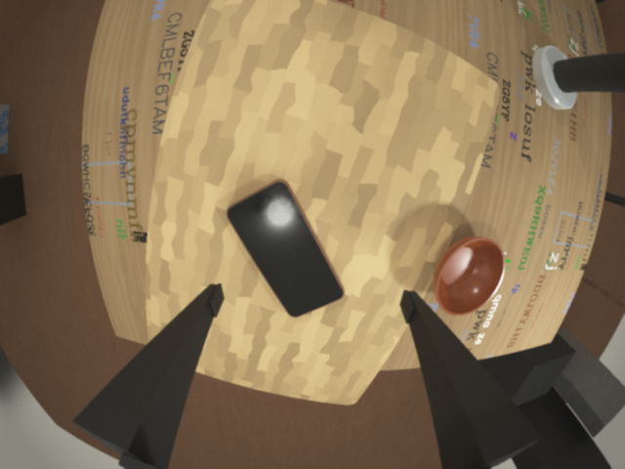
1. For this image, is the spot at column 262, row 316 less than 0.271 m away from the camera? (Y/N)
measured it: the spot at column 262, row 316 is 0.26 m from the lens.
Y
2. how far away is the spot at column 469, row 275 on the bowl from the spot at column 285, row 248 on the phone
From the spot at column 285, row 248 on the phone to the spot at column 469, row 275 on the bowl it is 0.2 m.
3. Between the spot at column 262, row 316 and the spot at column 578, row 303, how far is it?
The 3D distance between the spot at column 578, row 303 and the spot at column 262, row 316 comes to 2.298 m.
